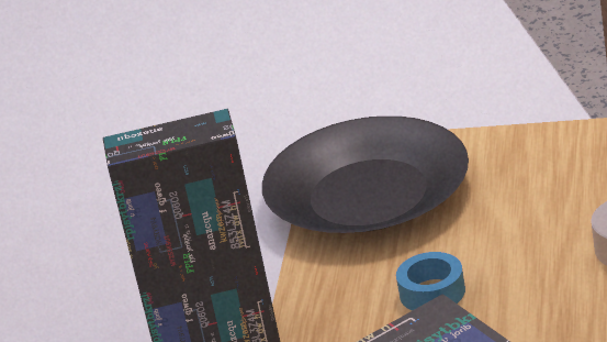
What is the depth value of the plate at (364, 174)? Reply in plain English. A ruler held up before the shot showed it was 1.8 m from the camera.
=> 1.8 m.
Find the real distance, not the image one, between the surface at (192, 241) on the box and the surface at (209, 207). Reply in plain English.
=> 0.03 m
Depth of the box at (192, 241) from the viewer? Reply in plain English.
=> 1.56 m from the camera.
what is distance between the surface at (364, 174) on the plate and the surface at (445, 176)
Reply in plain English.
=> Straight line: 0.08 m.
